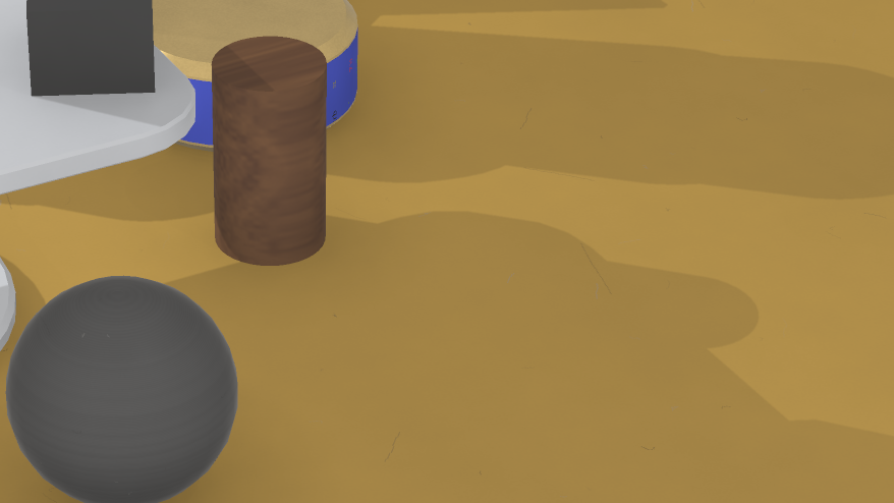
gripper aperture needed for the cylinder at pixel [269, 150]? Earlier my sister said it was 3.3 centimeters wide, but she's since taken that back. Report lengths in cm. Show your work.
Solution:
Depth ≈ 94.4 cm
Edges: (213, 150), (325, 150)
Size in the image = 325 - 213 = 112 px
Focal length ≈ 2920 px
Physical size = depth · size in the image / focal length = 94.4 · 112 / 2920 = 3.6 cm
